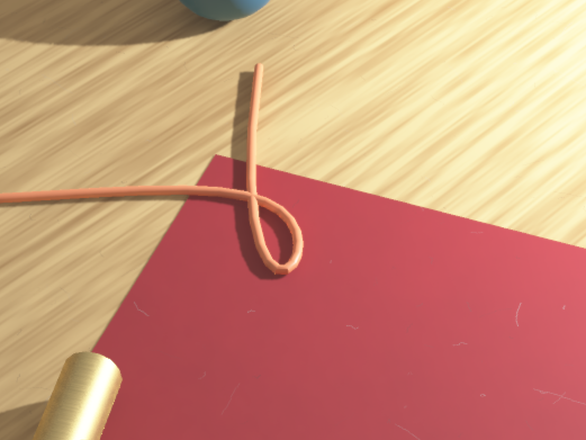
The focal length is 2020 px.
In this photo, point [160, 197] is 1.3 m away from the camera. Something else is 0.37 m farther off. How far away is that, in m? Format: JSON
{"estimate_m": 1.67}
